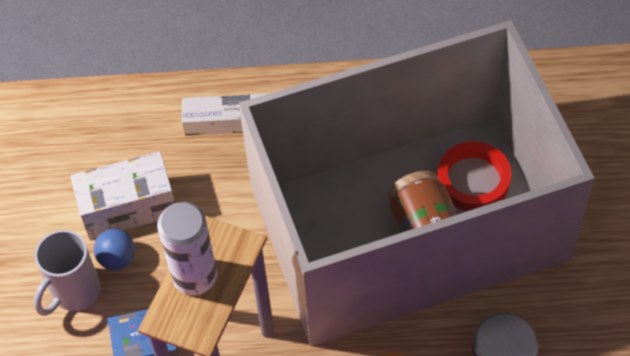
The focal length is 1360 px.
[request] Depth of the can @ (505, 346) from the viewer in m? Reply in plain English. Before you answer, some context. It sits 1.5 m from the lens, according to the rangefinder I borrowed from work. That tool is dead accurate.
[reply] 1.5 m from the camera.
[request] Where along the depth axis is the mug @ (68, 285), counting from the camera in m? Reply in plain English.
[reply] It's 1.5 m away.
